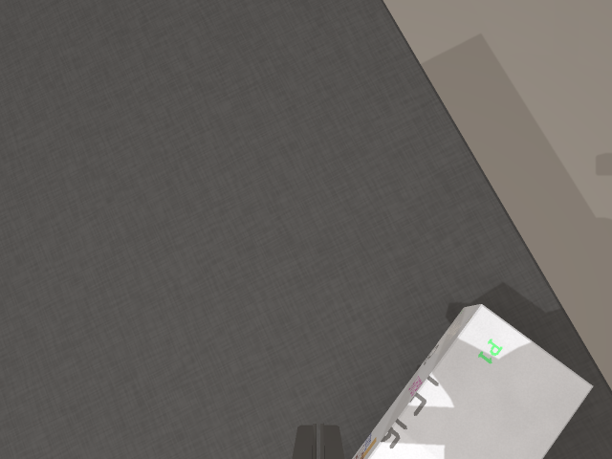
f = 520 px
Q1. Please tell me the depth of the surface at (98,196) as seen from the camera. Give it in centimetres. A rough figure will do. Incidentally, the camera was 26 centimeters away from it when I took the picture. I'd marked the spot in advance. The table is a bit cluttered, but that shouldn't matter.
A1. The depth is 26 centimeters.

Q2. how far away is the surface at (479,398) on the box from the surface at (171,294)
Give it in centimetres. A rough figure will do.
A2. I get 14 centimeters.

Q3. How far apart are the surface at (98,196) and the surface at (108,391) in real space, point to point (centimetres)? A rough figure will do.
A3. Straight line: 9 centimeters.

